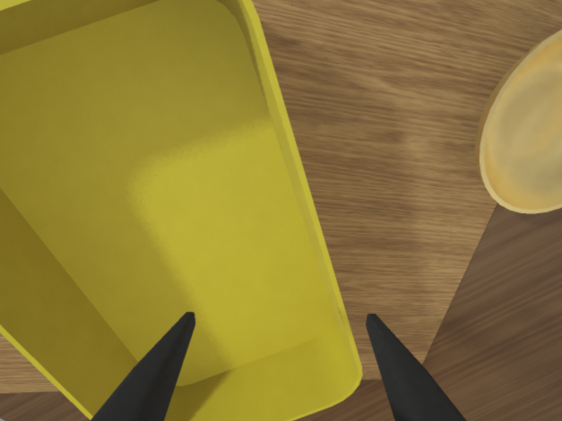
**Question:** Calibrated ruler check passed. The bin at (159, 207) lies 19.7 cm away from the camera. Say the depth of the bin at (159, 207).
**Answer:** 19.7 cm.

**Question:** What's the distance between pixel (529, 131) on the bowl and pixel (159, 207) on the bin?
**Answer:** 25.5 cm.

